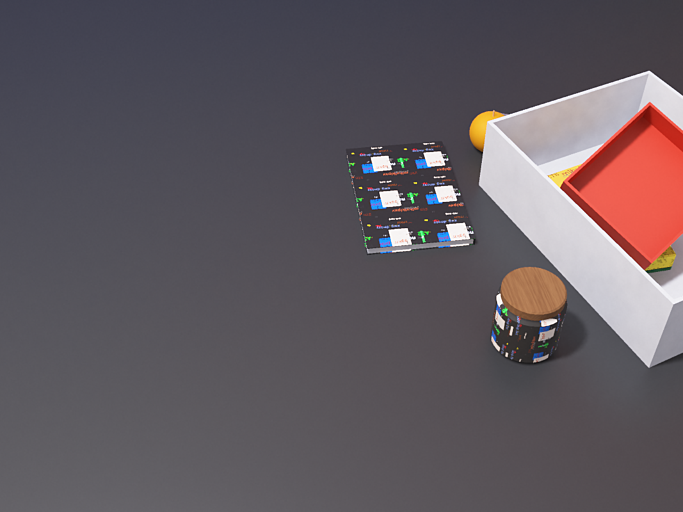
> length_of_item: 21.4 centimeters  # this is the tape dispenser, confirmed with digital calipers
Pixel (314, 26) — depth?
170.4 centimeters.
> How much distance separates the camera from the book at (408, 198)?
132.4 centimeters.
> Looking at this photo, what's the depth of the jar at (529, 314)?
105.3 centimeters.
